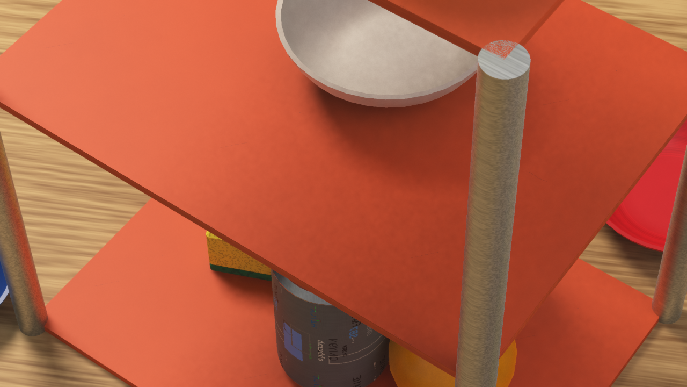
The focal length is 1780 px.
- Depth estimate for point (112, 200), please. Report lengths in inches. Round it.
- 49 inches
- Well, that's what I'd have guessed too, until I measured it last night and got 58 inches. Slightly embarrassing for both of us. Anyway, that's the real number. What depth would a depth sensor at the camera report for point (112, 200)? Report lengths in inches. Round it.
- 58 inches
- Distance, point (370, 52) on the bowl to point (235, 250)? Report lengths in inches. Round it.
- 11 inches
